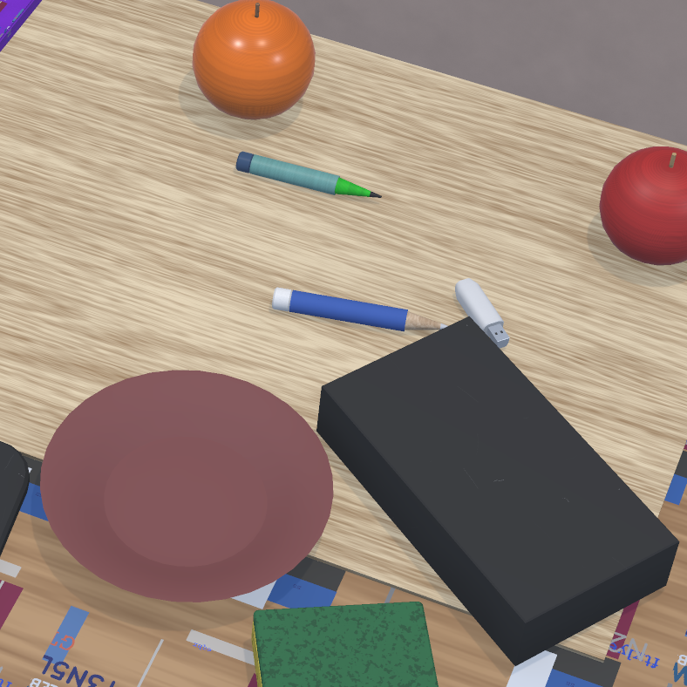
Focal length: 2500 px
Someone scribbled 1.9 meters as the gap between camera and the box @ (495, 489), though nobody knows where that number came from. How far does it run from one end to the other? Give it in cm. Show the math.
Depth ≈ 135.1 cm
Opposite edges: (386, 354), (607, 615)
Apparent span = √((607 − 386)² + (615 − 354)²) = 342 px
Real span = depth × apparent span / focal length = 135.1 × 342 / 2500 = 18.5 cm
